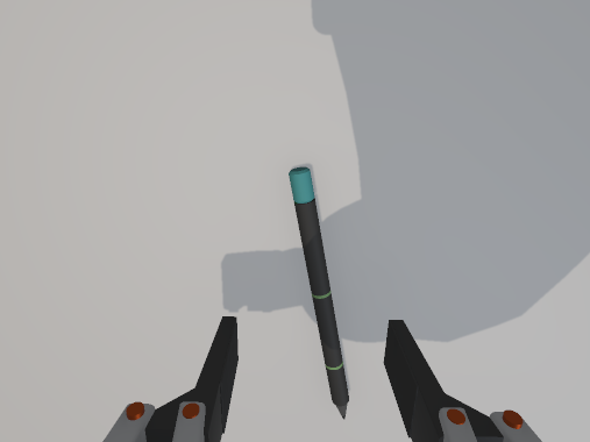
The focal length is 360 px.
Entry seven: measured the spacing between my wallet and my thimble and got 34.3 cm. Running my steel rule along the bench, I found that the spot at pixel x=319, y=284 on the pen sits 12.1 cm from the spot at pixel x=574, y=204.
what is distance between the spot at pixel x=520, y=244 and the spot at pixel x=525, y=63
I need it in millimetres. 81
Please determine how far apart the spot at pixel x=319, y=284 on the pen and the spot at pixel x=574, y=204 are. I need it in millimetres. 121
